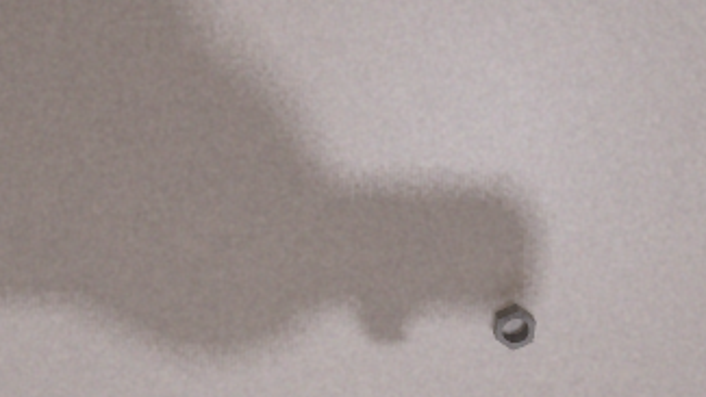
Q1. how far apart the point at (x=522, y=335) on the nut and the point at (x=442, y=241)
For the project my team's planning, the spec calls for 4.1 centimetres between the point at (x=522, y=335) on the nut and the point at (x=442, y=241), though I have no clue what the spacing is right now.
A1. Approximately 3.3 centimetres

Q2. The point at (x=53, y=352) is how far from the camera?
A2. Approximately 22.2 centimetres

